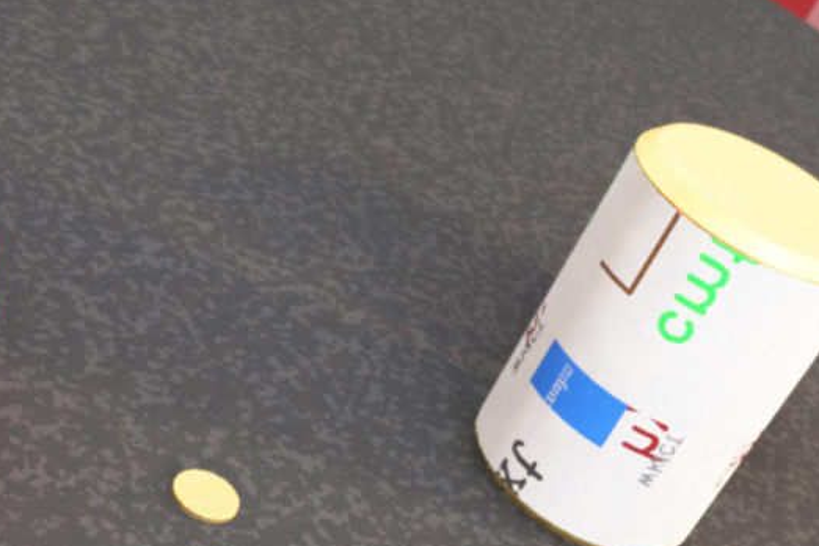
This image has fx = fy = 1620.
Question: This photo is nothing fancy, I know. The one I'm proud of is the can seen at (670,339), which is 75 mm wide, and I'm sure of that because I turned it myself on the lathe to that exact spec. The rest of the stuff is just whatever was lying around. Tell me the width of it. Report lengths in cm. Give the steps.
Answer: True size = 7.5 cm, as given
No estimate is needed, so the answer is 7.5 cm.
